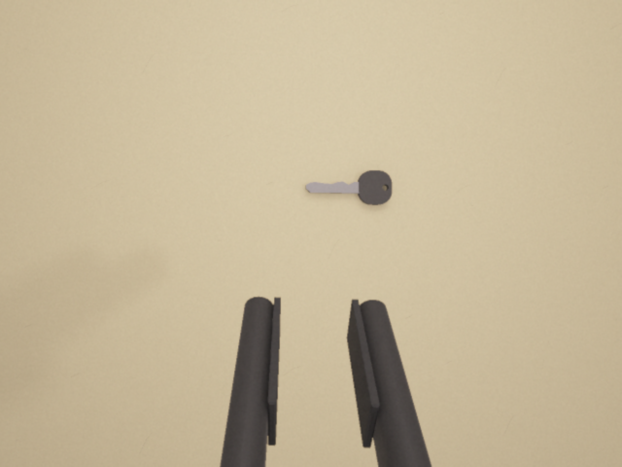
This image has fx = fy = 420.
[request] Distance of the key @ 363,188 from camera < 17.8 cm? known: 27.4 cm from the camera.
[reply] No.
